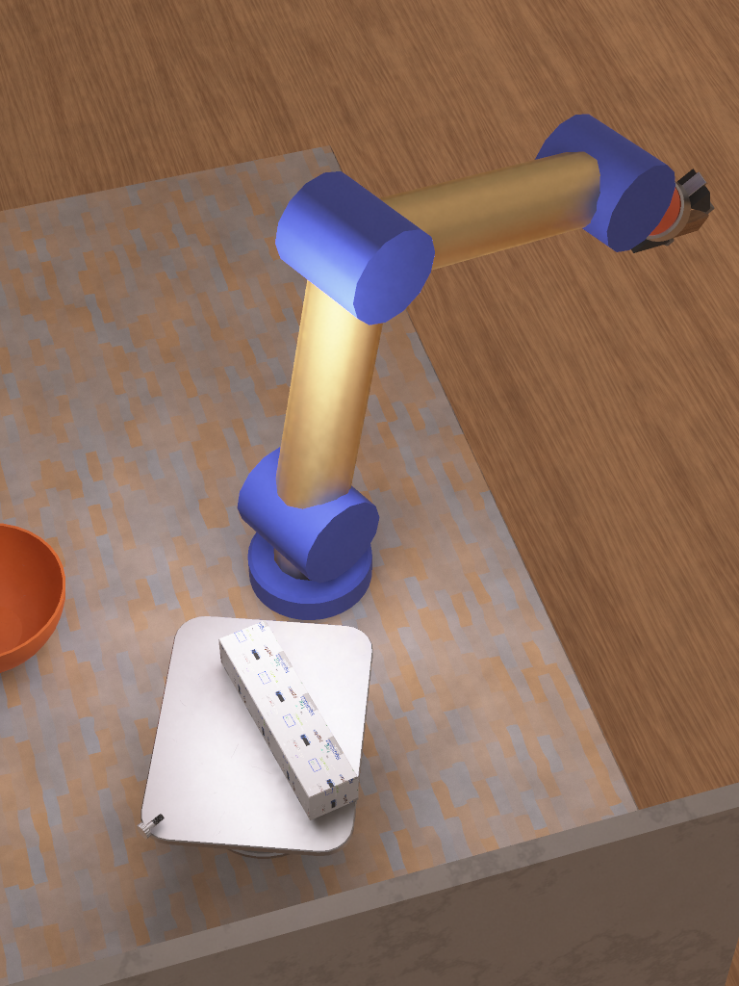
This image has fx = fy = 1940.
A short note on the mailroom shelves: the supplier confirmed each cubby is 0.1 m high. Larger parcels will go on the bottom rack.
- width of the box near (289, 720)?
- 0.05 m
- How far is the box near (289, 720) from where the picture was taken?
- 1.7 m
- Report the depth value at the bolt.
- 1.66 m
